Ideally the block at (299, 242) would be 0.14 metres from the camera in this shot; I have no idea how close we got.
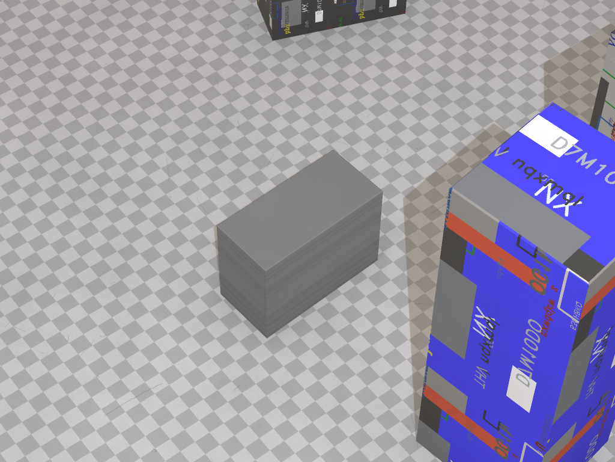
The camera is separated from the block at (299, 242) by 0.781 metres.
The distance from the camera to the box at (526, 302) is 0.626 metres.
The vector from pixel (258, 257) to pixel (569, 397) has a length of 0.191 metres.
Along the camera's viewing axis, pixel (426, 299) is 0.835 metres out.
